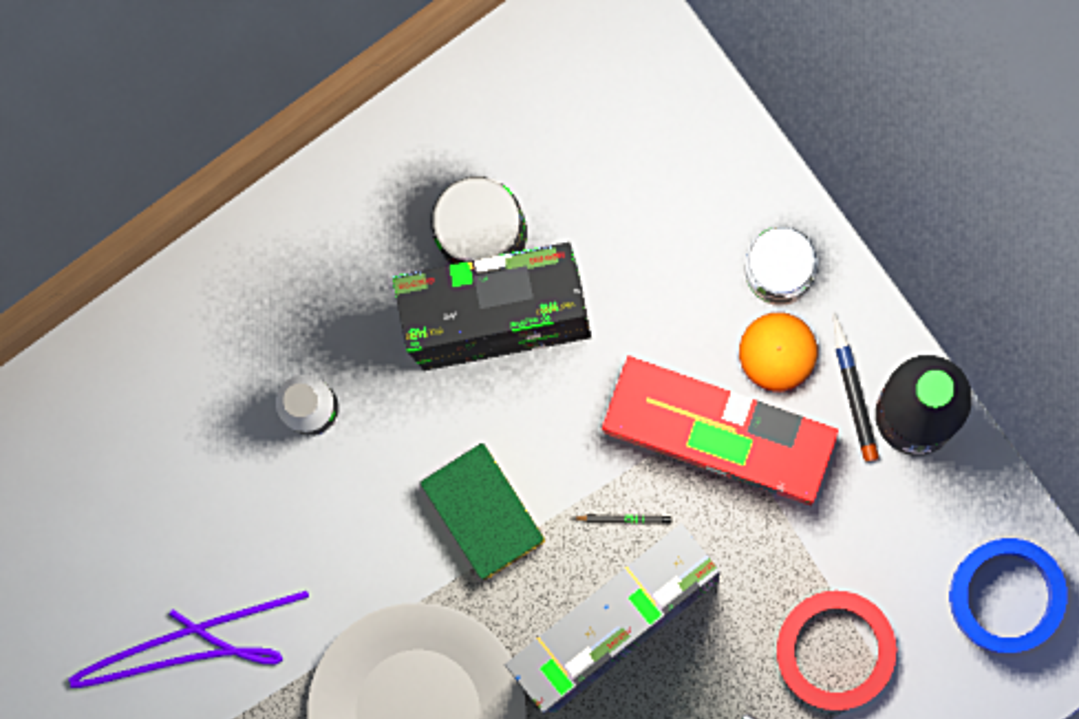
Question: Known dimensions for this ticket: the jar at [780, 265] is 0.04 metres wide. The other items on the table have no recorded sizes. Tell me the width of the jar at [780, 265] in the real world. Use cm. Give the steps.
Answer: Physical size ≈ 4.0 cm (as stated)
So the width is 4.0 cm.
